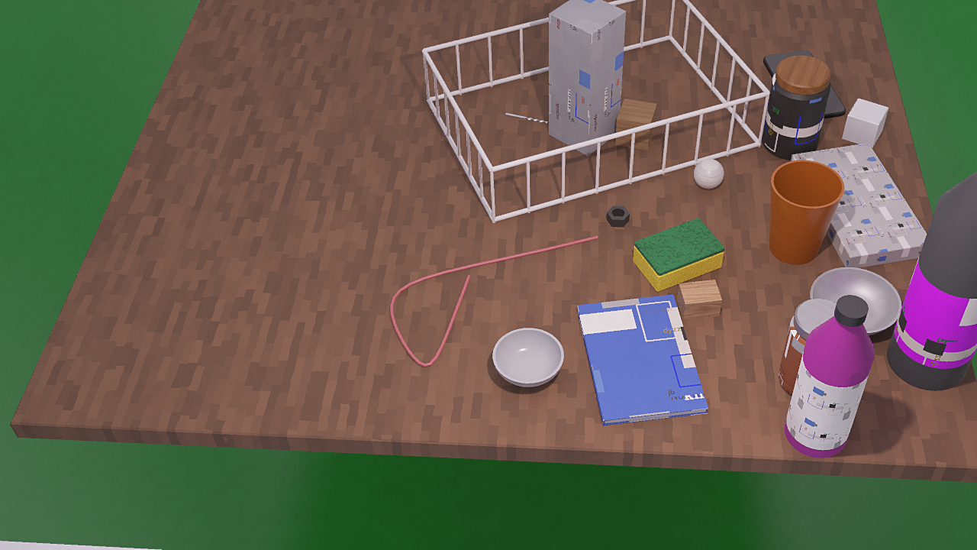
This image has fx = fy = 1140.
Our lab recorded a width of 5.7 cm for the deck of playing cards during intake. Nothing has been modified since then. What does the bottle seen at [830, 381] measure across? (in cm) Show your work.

Distance from the camera ~ 114.6 cm
Opposite edges: (800, 365), (864, 386)
Apparent span = sqrt((864 - 800)**2 + (386 - 365)**2) = 67 px
True span = distance from the camera * apparent span / focal length = 114.6 * 67 / 1140 = 6.7 cm
